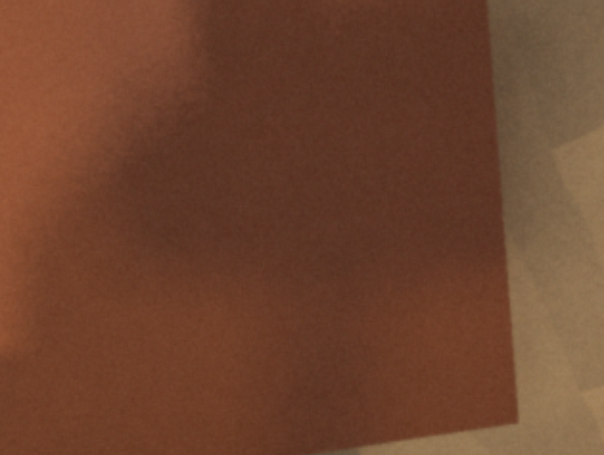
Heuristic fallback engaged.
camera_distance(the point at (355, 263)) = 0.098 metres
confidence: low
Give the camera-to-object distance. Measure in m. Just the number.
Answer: 0.079
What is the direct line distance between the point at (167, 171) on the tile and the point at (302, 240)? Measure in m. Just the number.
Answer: 0.022
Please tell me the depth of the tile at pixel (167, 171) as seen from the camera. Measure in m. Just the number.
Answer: 0.074
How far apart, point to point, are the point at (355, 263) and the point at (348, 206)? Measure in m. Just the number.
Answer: 0.01
